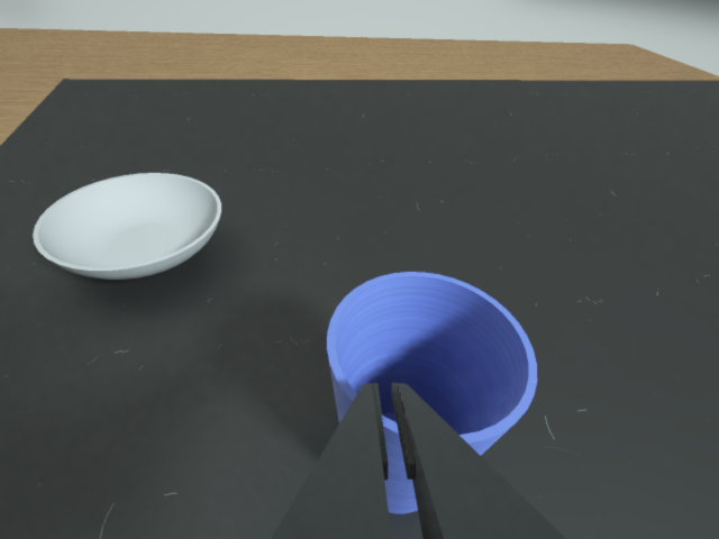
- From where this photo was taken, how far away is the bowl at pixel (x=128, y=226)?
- About 13.7 inches.
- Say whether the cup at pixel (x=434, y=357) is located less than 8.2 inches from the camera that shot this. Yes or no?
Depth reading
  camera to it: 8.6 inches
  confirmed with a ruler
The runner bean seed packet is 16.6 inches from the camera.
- No.
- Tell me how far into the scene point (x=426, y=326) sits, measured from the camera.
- About 8.2 inches.
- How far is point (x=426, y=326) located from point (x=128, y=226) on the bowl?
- About 12.1 inches.
